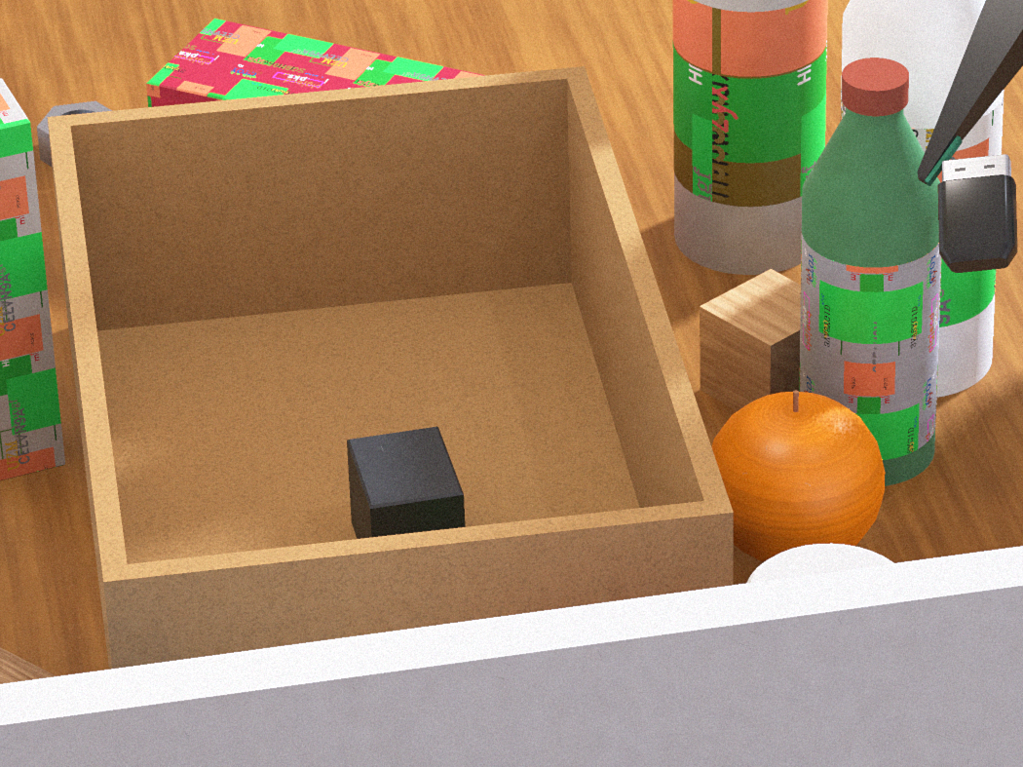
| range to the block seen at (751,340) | 203 centimetres |
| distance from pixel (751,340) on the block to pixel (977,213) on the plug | 31 centimetres |
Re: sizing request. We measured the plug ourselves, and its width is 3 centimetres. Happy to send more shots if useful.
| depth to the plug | 165 centimetres |
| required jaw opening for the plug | 3 centimetres |
